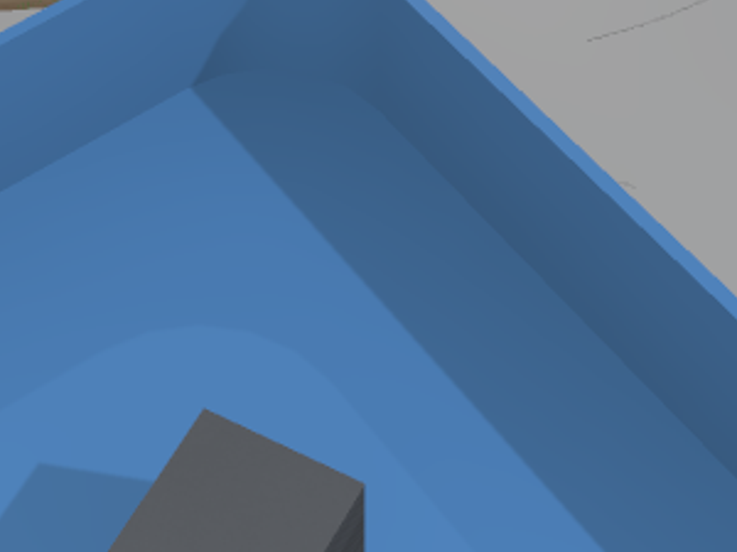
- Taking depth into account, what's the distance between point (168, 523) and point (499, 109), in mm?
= 96
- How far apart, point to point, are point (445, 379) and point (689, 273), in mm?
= 52
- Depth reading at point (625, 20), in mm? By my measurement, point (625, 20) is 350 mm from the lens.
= 350
